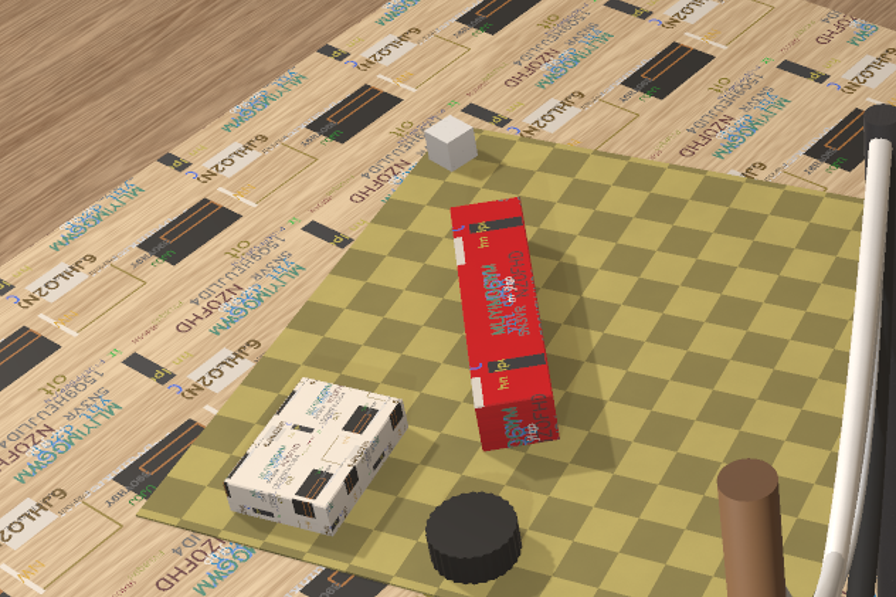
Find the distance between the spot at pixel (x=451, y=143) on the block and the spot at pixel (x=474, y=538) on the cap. Approx. 0.38 meters.
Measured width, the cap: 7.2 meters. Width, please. Roughly 0.05 meters. The 7.2 meters figure must have the wrong number or unit.
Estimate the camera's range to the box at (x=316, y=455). Approx. 1.28 meters.
